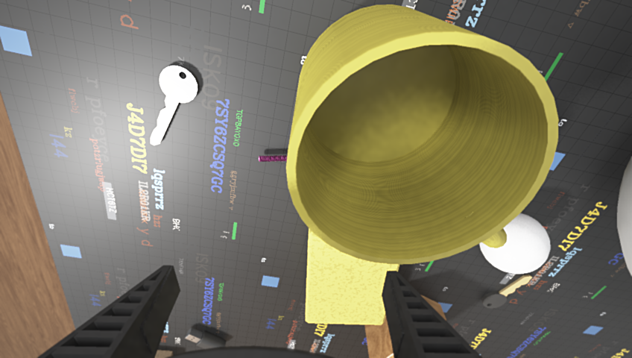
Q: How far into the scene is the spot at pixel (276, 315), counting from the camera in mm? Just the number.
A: 286
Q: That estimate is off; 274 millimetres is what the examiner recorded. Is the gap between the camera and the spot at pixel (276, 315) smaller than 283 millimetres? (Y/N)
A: Y
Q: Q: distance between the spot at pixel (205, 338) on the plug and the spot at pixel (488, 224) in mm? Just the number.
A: 260
